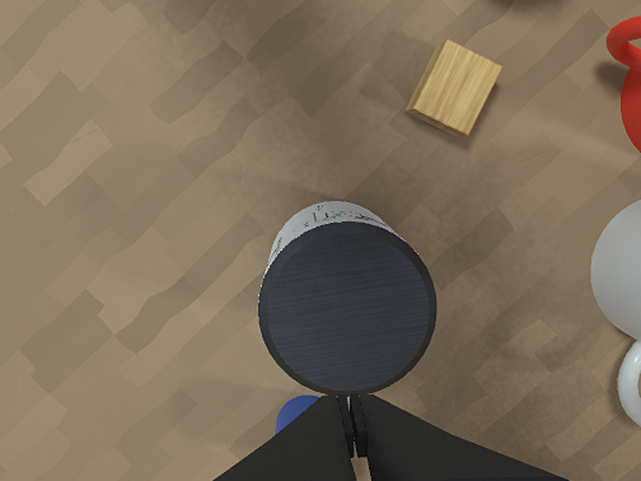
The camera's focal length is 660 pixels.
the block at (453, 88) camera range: 13 inches
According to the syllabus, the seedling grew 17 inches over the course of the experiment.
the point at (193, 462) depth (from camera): 15 inches
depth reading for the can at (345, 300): 11 inches
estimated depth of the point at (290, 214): 15 inches
